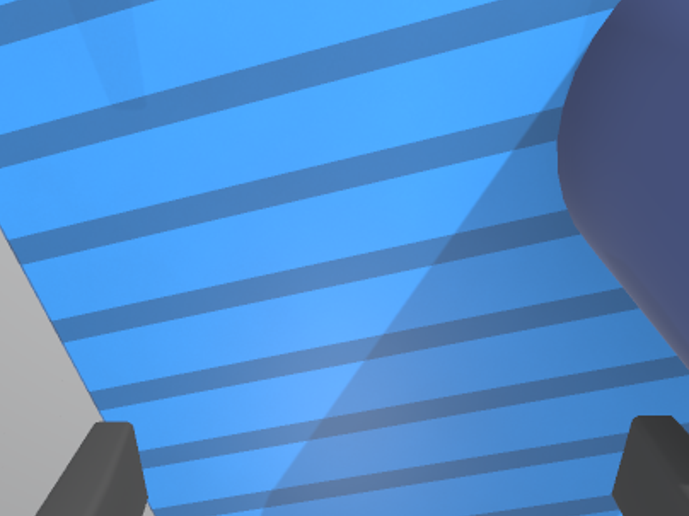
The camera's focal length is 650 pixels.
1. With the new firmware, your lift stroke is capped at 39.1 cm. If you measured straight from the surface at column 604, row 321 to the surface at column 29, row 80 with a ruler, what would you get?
16.2 cm
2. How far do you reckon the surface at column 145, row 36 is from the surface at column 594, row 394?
15.8 cm
